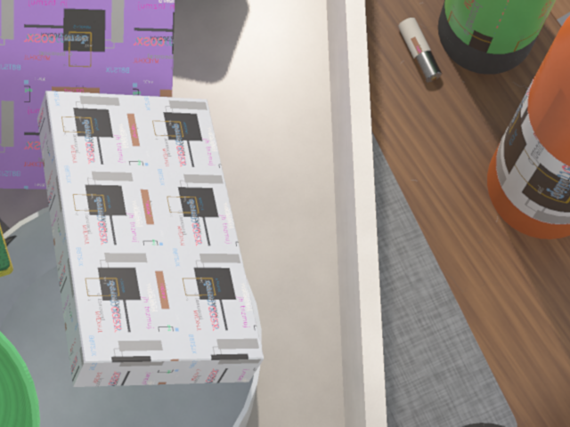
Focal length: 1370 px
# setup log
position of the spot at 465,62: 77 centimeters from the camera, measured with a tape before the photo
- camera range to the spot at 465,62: 77 centimeters
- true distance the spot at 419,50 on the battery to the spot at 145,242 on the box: 23 centimeters
